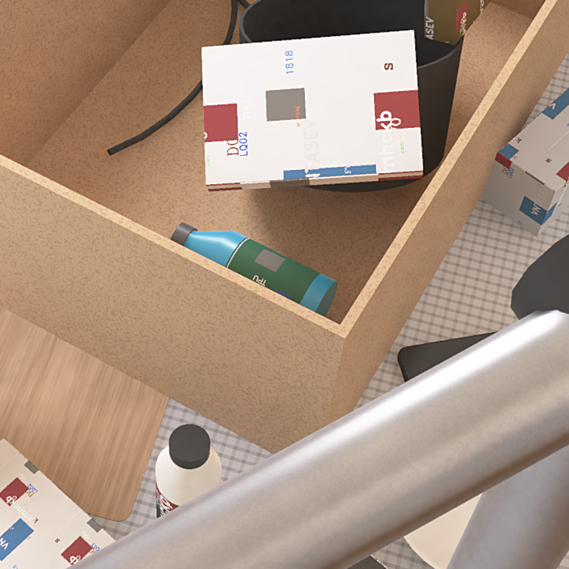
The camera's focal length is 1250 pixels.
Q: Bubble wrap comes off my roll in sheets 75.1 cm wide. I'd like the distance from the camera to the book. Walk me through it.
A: Actual size ≈ 12.3 cm
Endpoints: (305, 38), (314, 184)
Apparent size = √((314 - 305)² + (184 - 38)²) = 146 px
Depth = focal length × actual size / apparent size = 1250 × 12.3 / 146 = 105.3 cm
